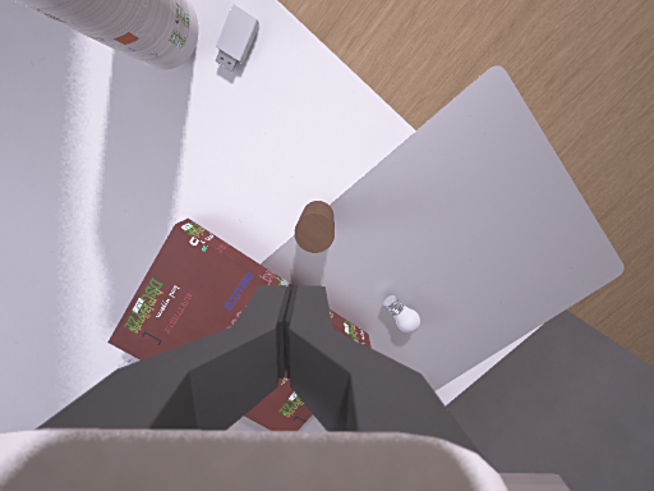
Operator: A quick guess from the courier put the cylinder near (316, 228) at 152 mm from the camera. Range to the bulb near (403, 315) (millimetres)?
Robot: 273
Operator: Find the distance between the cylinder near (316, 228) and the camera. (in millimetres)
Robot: 208
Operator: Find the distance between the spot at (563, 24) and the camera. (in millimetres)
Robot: 959
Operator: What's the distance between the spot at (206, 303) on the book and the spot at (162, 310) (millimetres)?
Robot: 41
